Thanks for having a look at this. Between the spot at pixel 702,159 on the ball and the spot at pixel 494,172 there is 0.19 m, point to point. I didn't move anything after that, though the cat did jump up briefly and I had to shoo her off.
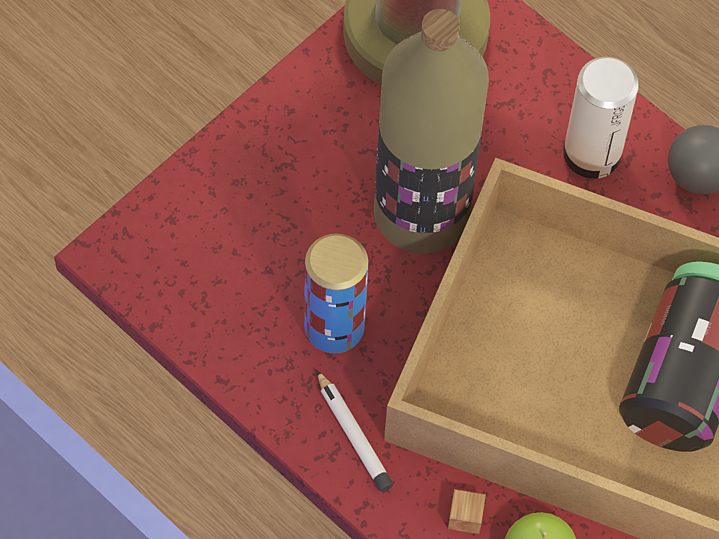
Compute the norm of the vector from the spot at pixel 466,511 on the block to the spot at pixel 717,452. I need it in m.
A straight line from the spot at pixel 466,511 on the block to the spot at pixel 717,452 would be 0.23 m long.
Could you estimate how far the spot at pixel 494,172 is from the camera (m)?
Measured from the camera, the spot at pixel 494,172 is 2.1 m away.
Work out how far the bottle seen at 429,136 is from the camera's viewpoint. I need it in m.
The bottle seen at 429,136 has a depth from the camera of 1.96 m.
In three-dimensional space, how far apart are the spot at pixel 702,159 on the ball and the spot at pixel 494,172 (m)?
Straight-line distance, the spot at pixel 702,159 on the ball to the spot at pixel 494,172: 0.19 m.
